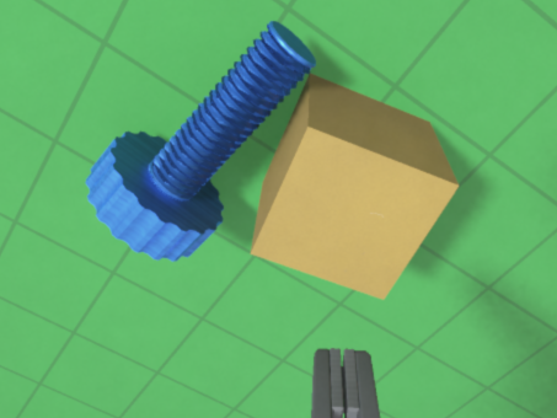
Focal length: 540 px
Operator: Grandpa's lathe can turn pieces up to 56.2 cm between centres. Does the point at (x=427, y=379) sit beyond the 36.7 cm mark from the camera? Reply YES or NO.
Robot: NO
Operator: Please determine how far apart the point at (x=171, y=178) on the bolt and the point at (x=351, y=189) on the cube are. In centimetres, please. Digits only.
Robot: 6.3
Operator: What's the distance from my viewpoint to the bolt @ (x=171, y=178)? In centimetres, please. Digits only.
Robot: 18.7
